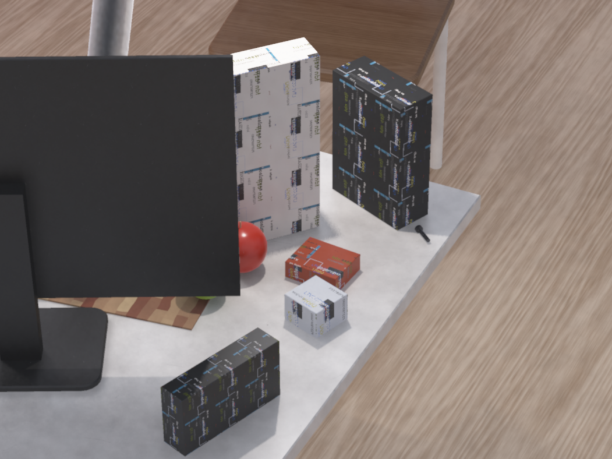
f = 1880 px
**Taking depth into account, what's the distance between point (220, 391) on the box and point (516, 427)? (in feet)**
4.3

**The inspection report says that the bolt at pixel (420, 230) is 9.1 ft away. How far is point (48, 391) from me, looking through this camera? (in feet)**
8.2

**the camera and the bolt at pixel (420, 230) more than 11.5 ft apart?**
nope

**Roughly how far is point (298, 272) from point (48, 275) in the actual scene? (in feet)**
1.3

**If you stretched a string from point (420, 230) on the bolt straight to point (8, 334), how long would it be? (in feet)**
2.1

